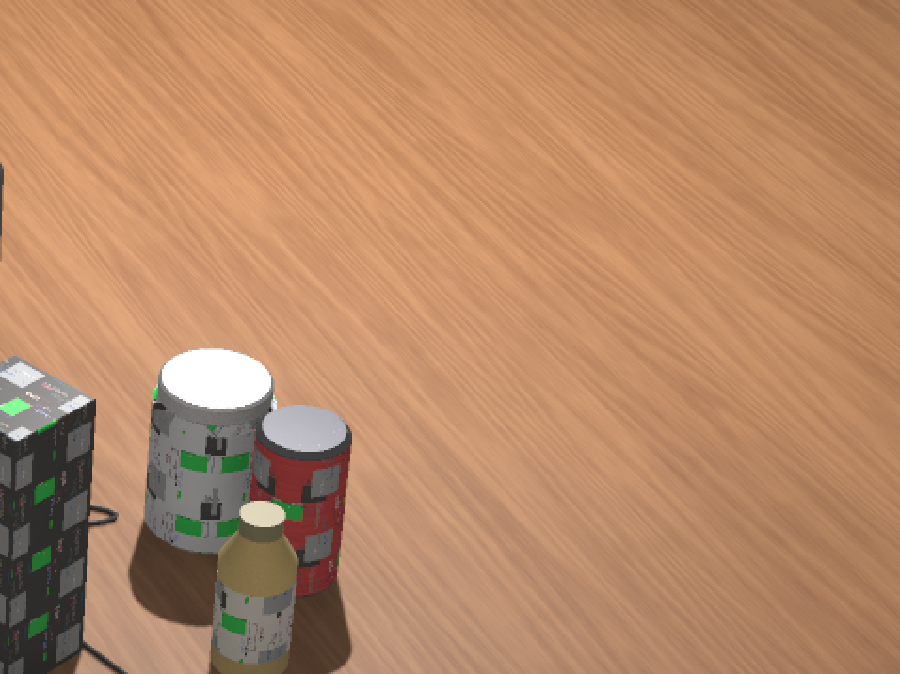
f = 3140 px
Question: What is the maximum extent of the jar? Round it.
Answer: It's about 14 cm long.

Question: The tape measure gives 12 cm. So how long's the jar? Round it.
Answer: 12 cm, going by the figure you gave.

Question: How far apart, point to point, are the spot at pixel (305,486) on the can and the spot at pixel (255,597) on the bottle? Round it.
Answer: It comes to 9 cm.

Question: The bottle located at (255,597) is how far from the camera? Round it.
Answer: It's 174 cm away.

